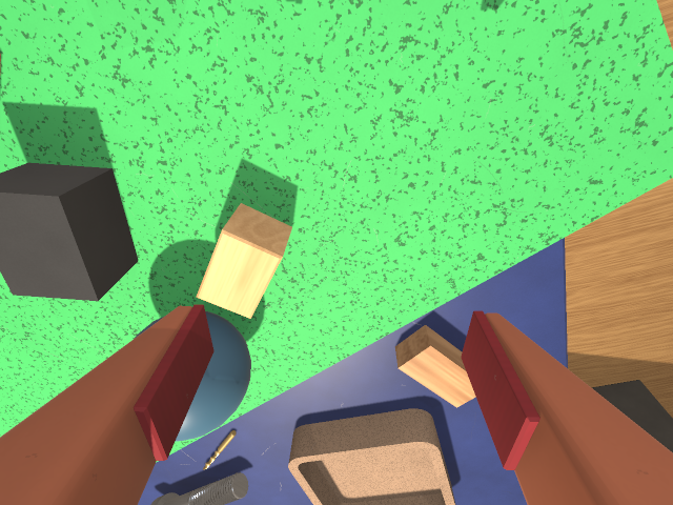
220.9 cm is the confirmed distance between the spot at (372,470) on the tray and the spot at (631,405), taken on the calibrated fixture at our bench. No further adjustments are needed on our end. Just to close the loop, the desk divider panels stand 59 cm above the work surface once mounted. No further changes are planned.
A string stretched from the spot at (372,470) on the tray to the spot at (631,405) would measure 220.9 cm.
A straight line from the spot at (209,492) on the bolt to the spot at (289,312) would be 28.6 cm long.
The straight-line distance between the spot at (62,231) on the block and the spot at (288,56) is 16.4 cm.
